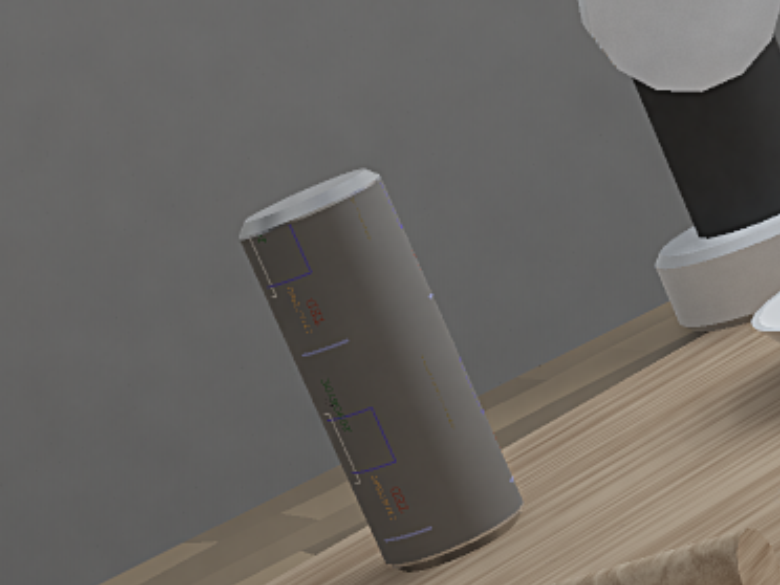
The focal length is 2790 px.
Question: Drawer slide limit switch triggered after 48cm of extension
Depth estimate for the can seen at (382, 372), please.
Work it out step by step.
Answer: Actual size ≈ 13.6 cm
Opposite edges: (302, 191), (464, 555)
Apparent size = √((464 - 302)² + (555 - 191)²) = 398 px
Depth = focal length × actual size / apparent size = 2790 × 13.6 / 398 = 95.3 cm
